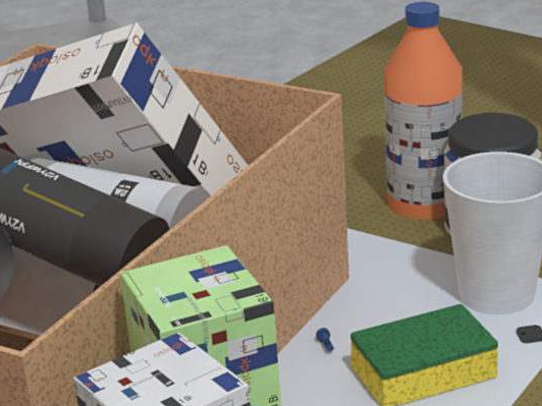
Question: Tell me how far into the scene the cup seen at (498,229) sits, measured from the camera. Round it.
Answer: 1.07m

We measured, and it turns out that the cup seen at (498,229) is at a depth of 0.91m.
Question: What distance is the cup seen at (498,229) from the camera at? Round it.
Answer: 0.91m

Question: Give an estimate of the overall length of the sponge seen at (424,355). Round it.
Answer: 0.09m

